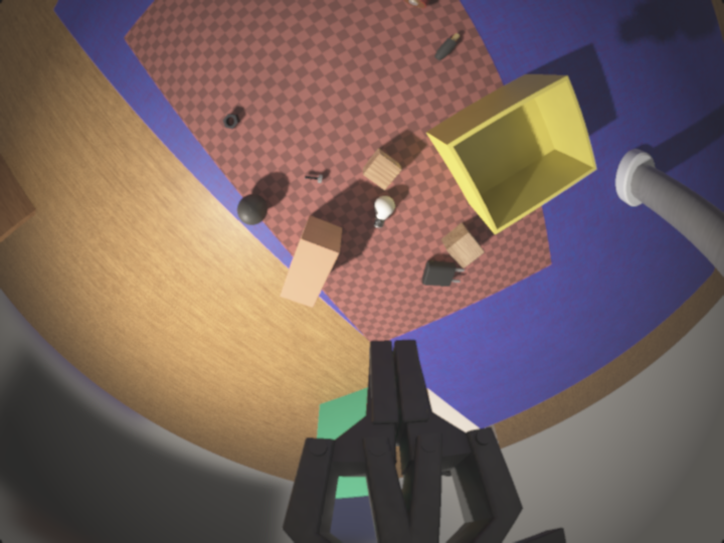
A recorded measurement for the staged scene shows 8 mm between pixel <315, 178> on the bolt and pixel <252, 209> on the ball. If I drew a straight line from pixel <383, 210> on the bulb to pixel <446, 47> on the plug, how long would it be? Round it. 19 cm
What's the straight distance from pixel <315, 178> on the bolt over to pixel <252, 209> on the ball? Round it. It looks closer to 8 cm, so I'd double-check that 8 mm.
